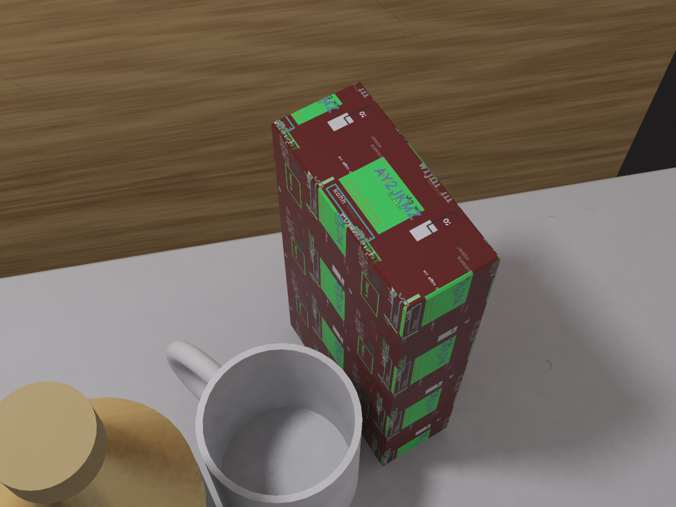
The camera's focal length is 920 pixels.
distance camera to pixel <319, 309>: 41 centimeters
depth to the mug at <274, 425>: 46 centimeters
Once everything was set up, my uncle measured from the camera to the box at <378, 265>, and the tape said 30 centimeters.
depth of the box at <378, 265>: 30 centimeters
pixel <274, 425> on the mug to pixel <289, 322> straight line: 6 centimeters
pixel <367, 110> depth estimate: 33 centimeters
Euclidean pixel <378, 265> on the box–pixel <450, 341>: 6 centimeters
